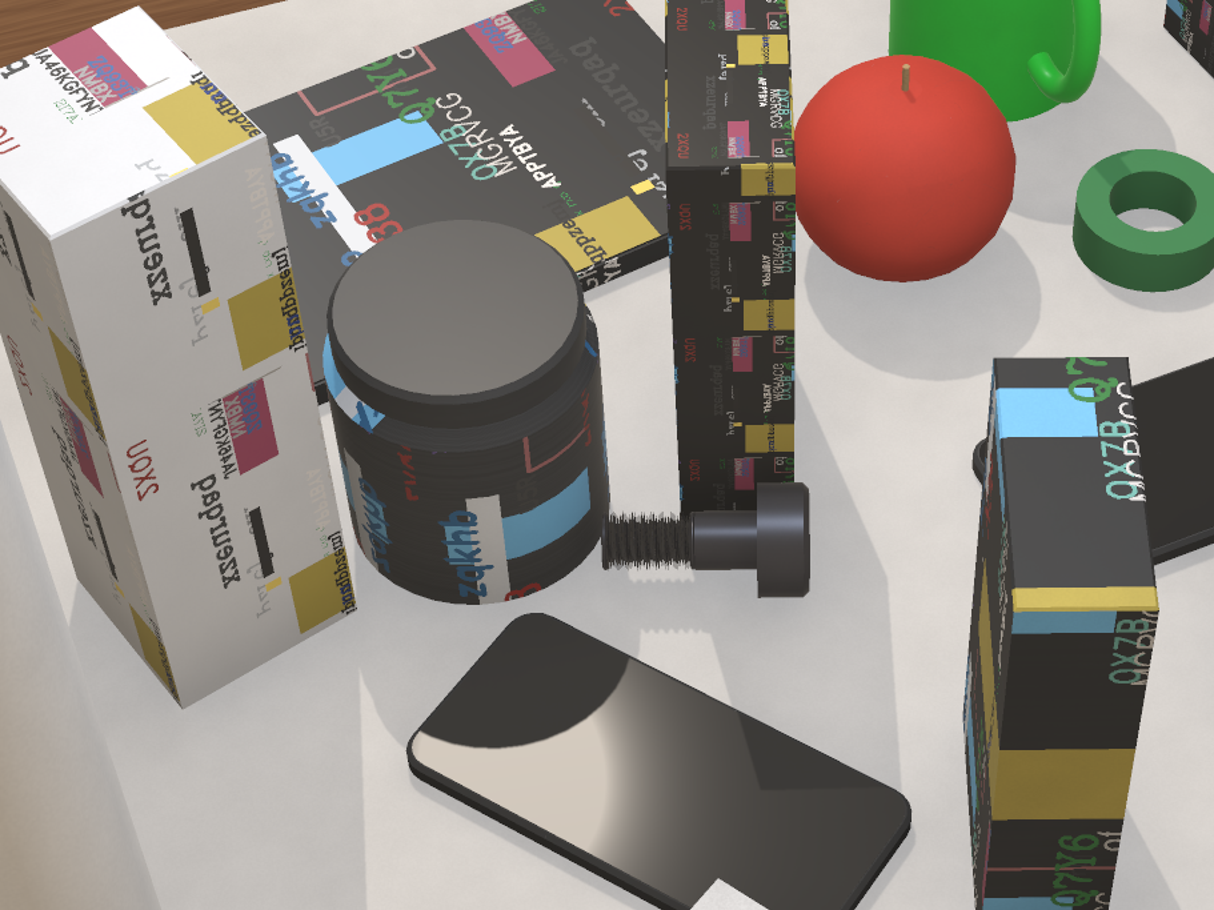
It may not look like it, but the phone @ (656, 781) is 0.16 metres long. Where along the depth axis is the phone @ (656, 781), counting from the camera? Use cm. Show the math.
True size ≈ 16.0 cm (given)
Opposite edges: (455, 686), (864, 893)
Apparent size = sqrt((864 - 455)^2 + (893 - 686)^2) = 458 px
Focal length ≈ 2800 px
Distance from the camera = focal length * true size / apparent size = 2800 * 16.0 / 458 = 97.8 cm
